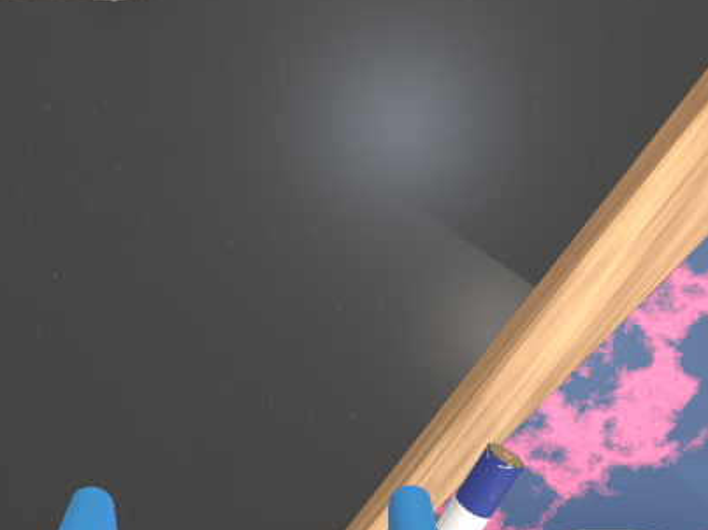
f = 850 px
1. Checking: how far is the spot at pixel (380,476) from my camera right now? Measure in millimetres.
1407 mm
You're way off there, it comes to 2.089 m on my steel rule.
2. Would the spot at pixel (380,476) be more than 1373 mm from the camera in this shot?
Yes
